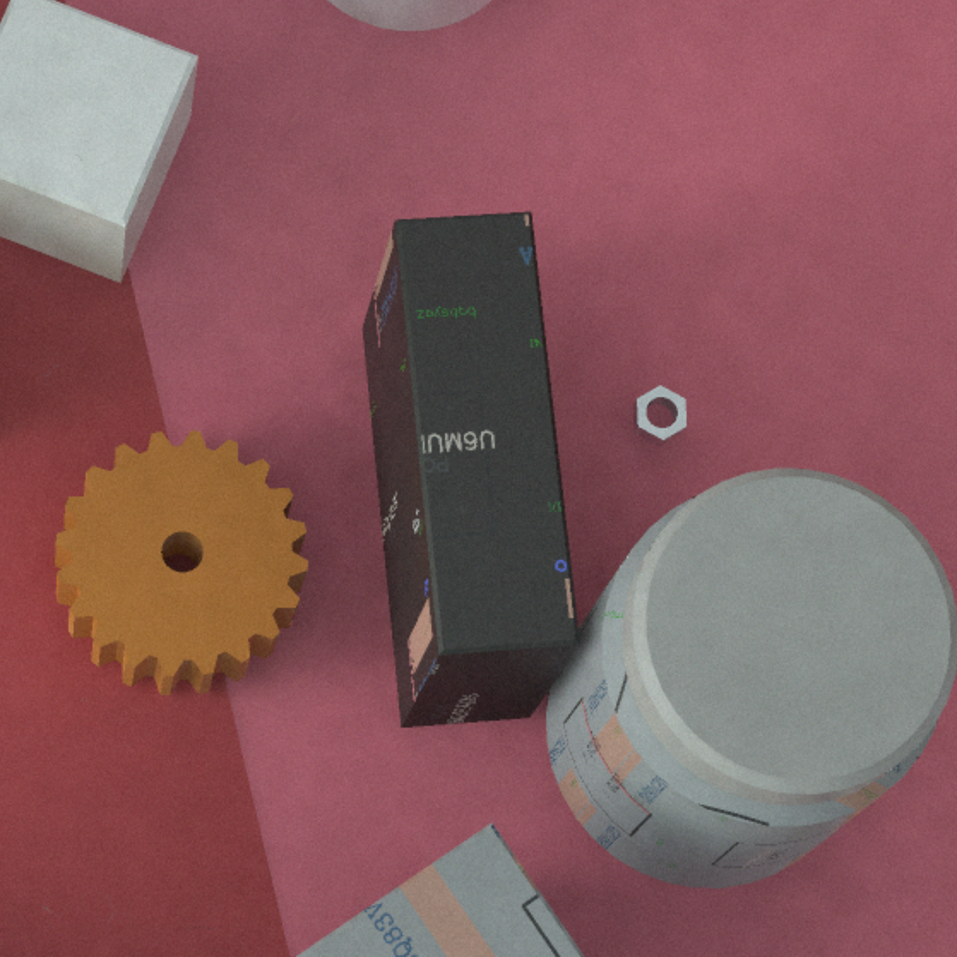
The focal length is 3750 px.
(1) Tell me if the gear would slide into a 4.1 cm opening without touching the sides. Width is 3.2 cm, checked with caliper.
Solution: yes
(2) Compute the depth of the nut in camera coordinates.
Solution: 53.1 cm
